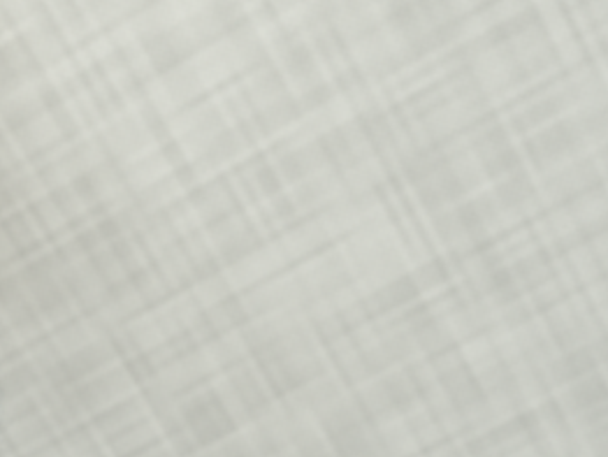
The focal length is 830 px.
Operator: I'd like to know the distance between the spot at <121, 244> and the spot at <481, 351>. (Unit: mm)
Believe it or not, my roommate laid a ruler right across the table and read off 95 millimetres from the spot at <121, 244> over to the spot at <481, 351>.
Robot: 95 millimetres
